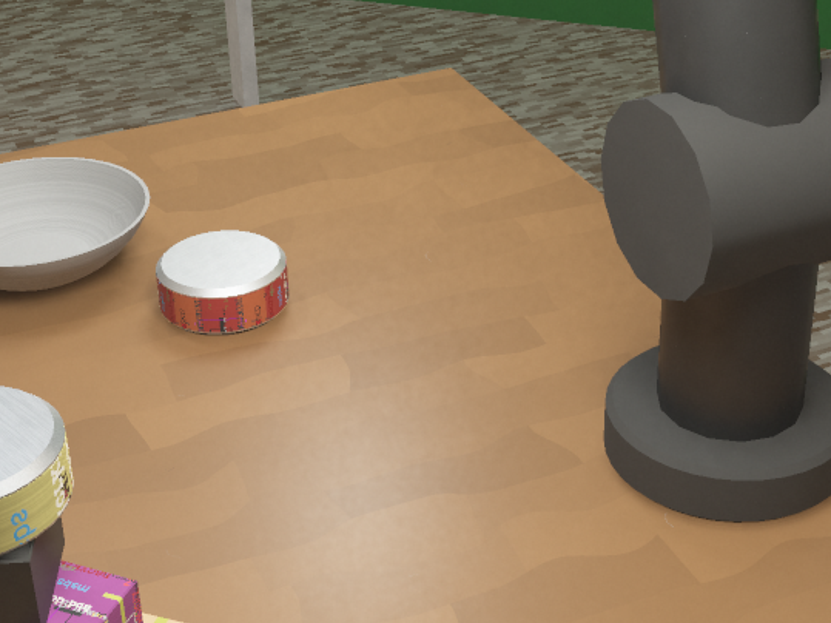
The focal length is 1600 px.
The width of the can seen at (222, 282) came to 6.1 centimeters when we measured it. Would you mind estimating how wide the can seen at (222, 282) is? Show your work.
True size = 6.1 cm (your figure)
Answer: 6.1 cm
